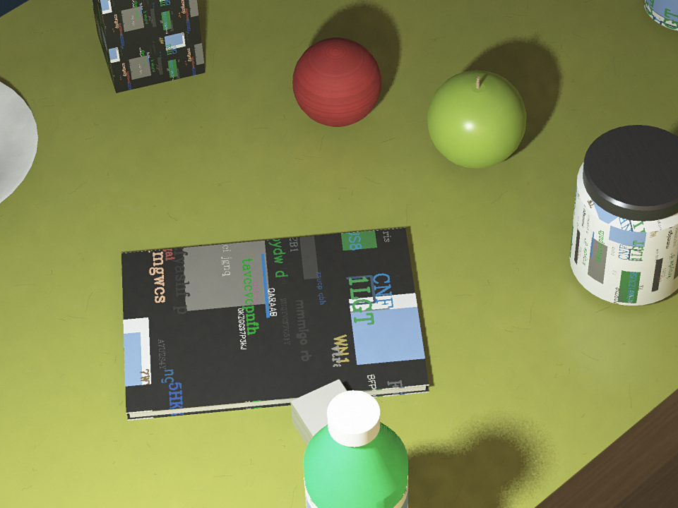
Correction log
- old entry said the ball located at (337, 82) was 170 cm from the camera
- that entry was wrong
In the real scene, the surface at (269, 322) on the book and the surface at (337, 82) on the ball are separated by 19.5 cm, point to point.
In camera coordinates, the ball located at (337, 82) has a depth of 144.1 cm.
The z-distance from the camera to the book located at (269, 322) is 136.4 cm.
